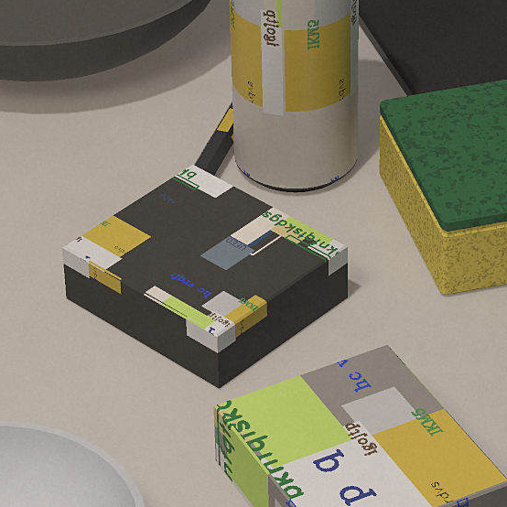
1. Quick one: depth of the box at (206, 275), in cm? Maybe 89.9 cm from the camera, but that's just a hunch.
106.4
